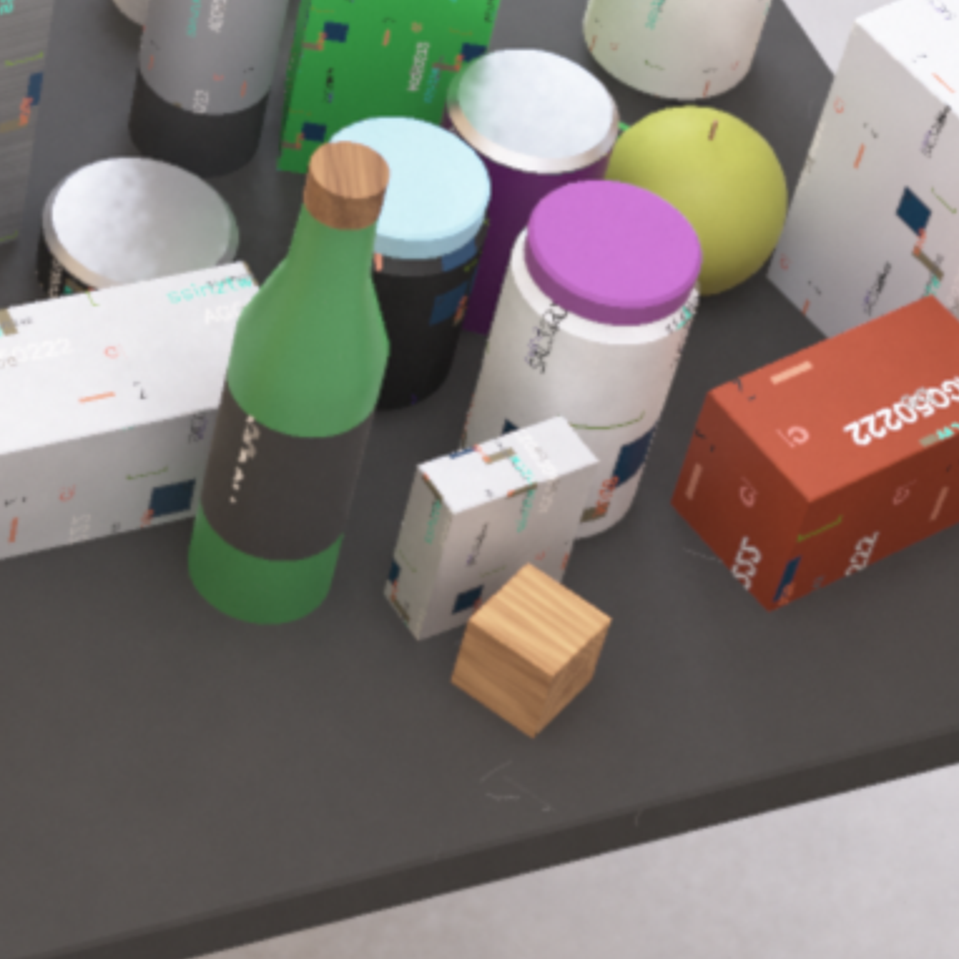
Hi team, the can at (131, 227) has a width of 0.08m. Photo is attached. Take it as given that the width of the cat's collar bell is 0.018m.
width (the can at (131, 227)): 0.08m.
